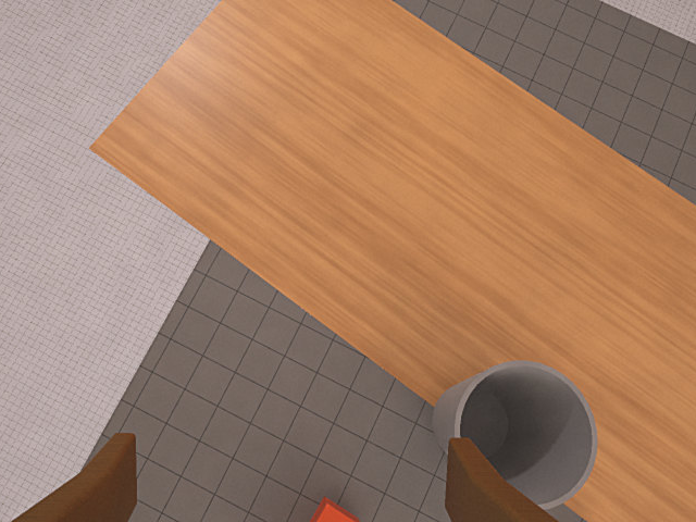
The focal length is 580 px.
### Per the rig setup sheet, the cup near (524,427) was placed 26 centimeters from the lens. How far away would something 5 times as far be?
130 centimeters.

